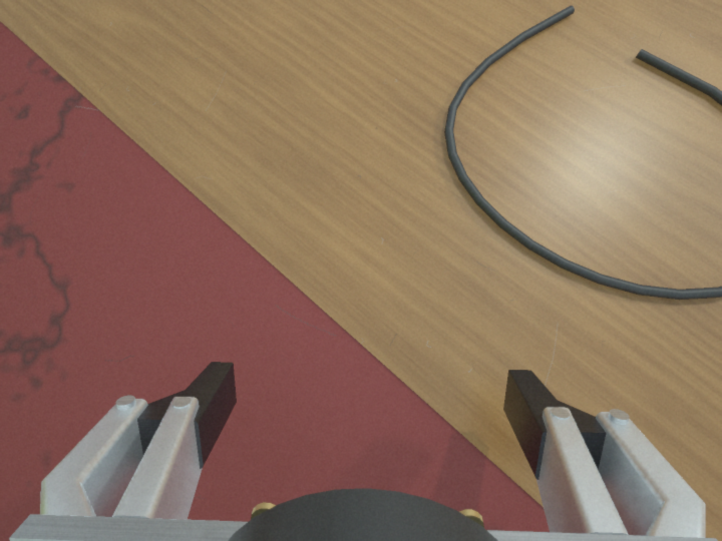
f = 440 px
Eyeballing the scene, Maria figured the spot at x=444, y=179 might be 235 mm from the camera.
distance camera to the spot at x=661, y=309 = 168 mm
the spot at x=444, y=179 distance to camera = 192 mm
